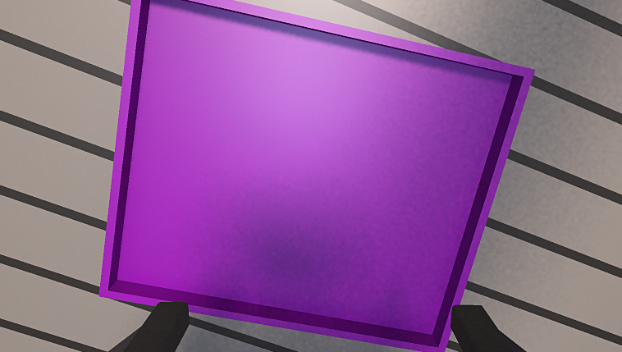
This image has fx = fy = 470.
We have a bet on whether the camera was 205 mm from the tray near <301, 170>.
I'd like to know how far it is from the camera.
About 267 mm
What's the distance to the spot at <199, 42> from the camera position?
About 249 mm
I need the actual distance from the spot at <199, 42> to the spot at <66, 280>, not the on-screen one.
About 162 mm
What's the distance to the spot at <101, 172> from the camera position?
About 268 mm
